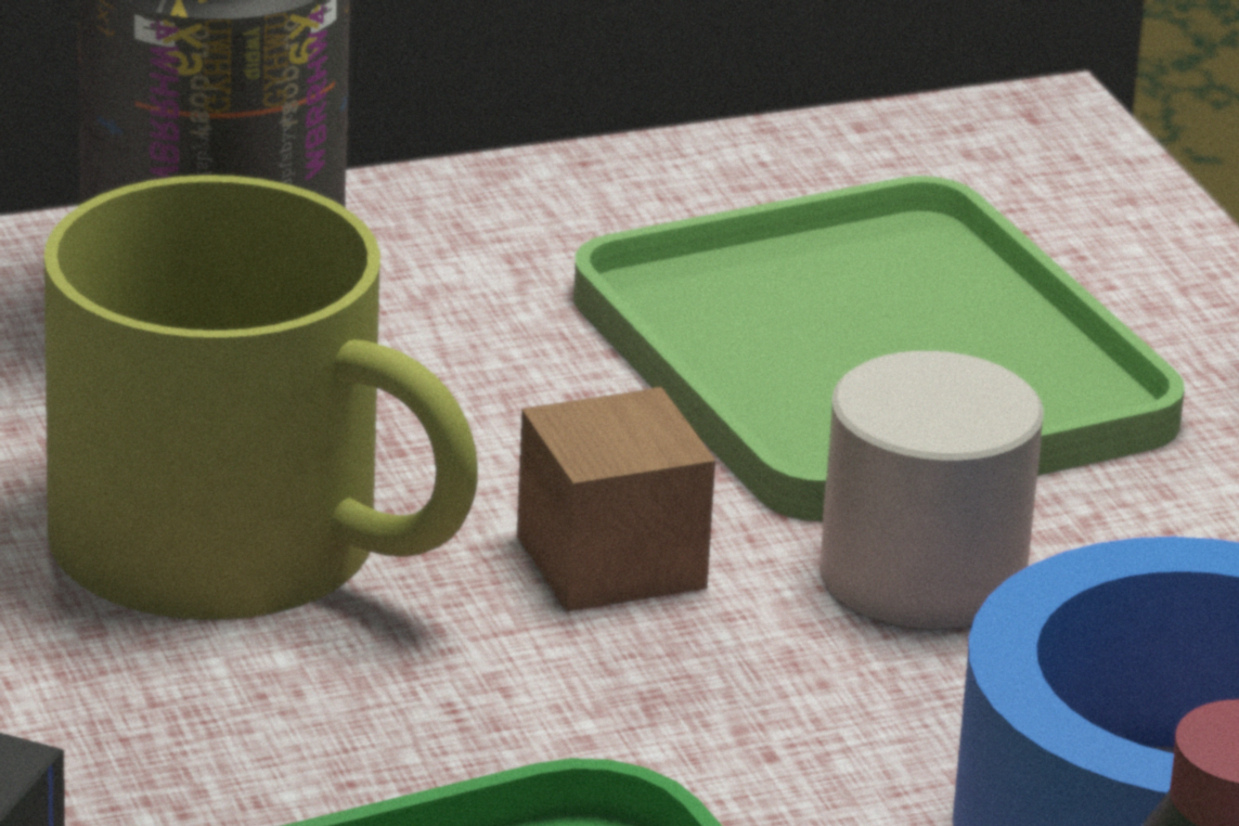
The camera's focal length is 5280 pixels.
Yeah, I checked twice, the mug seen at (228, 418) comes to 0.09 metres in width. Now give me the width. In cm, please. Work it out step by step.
True span = 9.0 cm, as given
No estimate is needed, so the answer is 9.0 cm.
